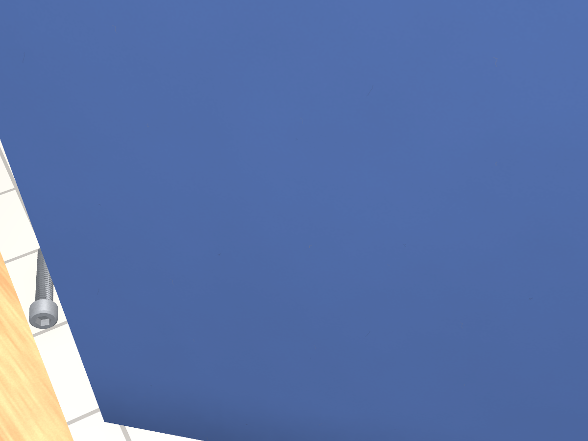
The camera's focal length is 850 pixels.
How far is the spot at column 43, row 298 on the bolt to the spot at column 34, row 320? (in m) About 0.012 m.
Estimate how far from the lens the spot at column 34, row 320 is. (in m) About 0.375 m.
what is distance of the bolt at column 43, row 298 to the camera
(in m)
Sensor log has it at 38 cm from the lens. 0.38 m.
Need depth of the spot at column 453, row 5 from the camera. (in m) About 0.18 m.
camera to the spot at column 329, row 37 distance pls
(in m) About 0.193 m.
